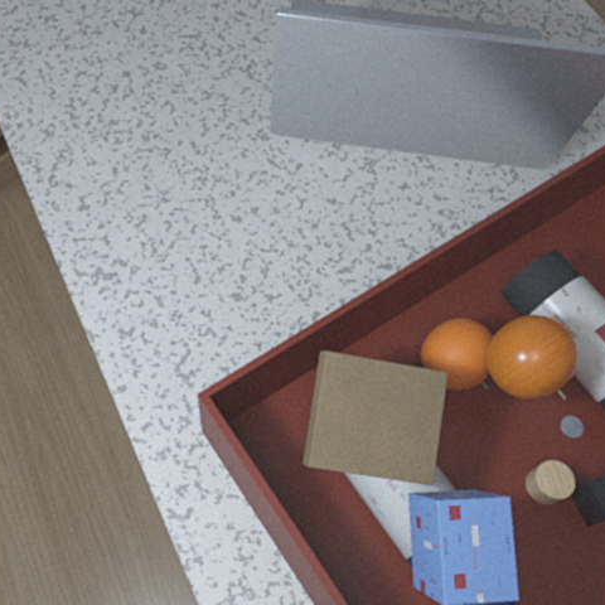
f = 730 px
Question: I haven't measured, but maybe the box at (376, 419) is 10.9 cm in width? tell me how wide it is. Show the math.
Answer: Distance from the camera ≈ 63.9 cm
Opposite edges: (311, 408), (441, 428)
Apparent size = √((441 − 311)² + (428 − 408)²) = 132 px
Real size = distance from the camera × apparent size ÷ focal length = 63.9 × 132 ÷ 730 = 11.6 cm
